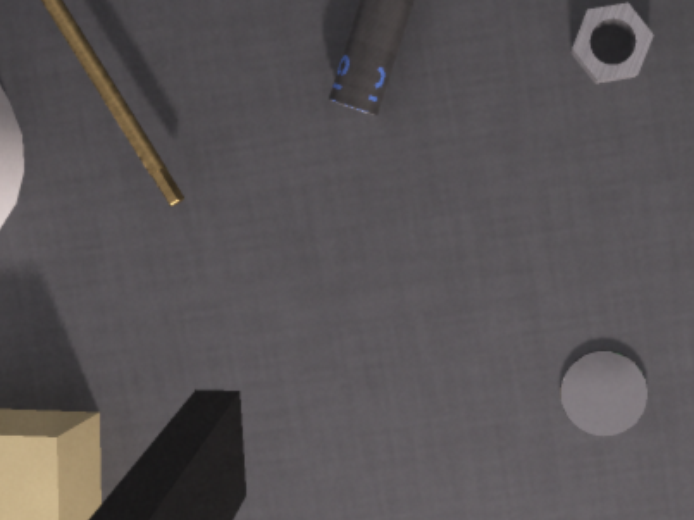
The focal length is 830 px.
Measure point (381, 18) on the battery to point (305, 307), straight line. 8.7 cm.
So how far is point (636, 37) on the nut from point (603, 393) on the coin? 10.1 cm.
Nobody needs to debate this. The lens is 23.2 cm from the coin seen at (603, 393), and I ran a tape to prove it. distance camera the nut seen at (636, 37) 21.1 cm.
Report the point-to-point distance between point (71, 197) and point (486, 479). 14.7 cm.
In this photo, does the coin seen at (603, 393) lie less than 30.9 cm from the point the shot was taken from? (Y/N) Y.
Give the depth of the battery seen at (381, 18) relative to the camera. 22.2 cm.
